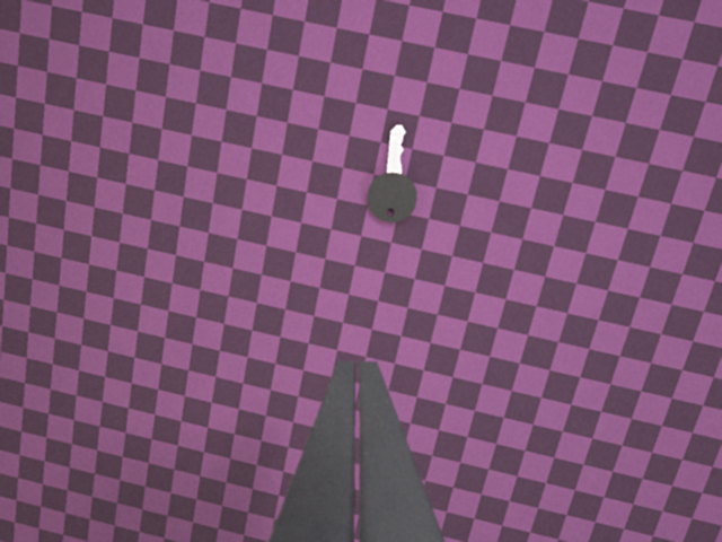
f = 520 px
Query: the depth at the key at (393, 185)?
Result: 26 cm
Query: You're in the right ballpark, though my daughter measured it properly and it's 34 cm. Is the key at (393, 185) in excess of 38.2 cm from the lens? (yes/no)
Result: No
